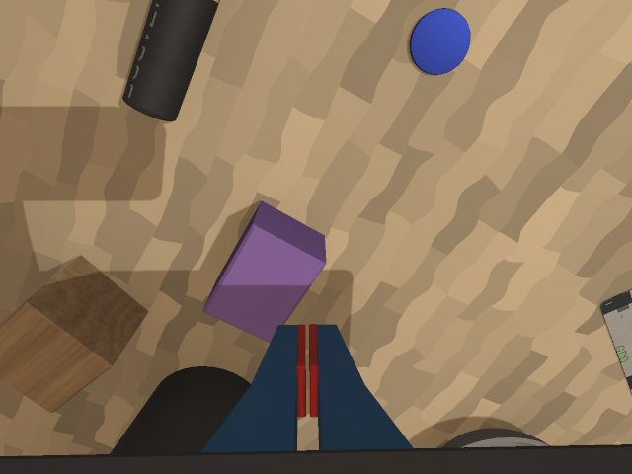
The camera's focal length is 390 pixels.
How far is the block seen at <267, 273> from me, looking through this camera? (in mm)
The block seen at <267, 273> sits about 144mm away.
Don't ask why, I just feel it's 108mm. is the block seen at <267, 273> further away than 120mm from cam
Yes
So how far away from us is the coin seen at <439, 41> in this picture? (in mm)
Around 136mm.
